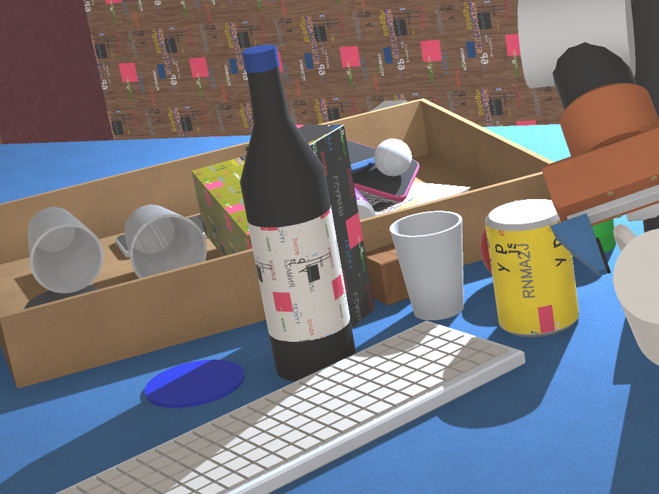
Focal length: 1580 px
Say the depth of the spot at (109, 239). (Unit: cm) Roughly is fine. 191cm
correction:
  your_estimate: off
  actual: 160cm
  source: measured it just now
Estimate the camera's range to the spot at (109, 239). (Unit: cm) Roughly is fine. 160cm
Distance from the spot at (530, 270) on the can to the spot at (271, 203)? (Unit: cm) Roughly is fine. 20cm
